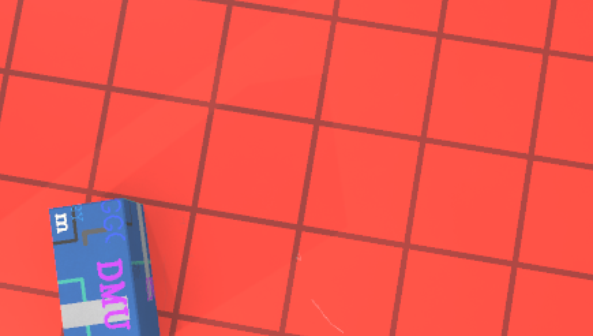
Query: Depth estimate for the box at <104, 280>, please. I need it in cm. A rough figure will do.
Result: ~33 centimetres.
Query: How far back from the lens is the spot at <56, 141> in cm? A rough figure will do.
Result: ~39 centimetres.
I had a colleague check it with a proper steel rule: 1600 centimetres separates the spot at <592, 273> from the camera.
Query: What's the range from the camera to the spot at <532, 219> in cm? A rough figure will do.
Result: ~39 centimetres.
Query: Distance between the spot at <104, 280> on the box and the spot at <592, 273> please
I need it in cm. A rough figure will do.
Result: ~24 centimetres.
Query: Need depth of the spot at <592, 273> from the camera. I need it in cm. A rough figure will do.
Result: It looks closer to 39 centimetres, so I'd double-check that 1600 centimetres.
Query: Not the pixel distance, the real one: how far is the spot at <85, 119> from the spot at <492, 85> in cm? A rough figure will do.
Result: ~22 centimetres.
